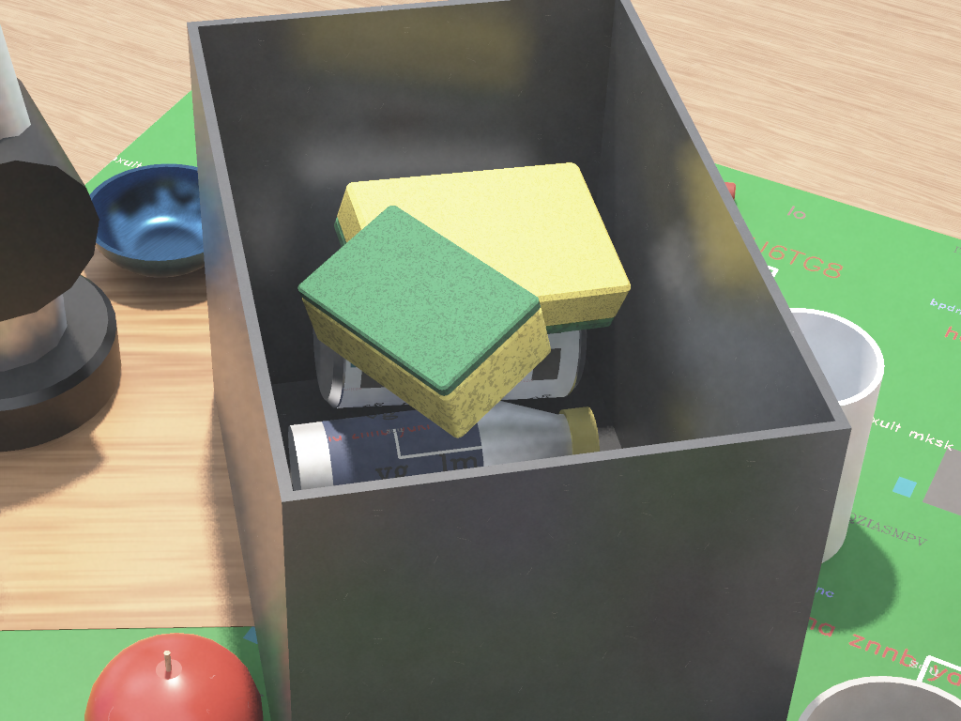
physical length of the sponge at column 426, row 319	9.2 cm
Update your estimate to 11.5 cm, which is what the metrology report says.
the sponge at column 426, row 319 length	11.5 cm
